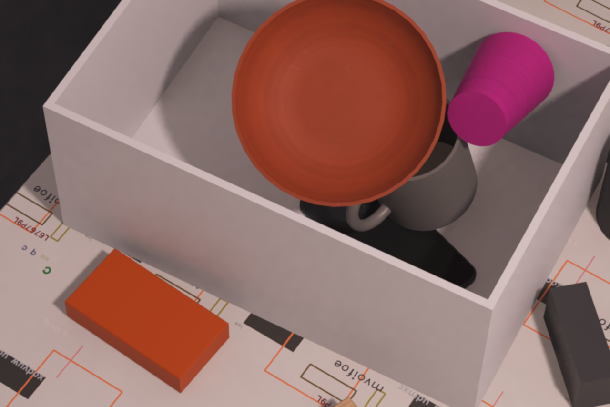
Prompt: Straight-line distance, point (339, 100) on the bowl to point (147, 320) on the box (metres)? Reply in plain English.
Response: roughly 0.23 metres

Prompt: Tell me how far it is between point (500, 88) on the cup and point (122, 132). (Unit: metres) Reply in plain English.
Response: Around 0.34 metres, point to point.

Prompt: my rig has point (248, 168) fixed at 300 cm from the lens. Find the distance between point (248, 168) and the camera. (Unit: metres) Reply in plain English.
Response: The depth is 3 metres.

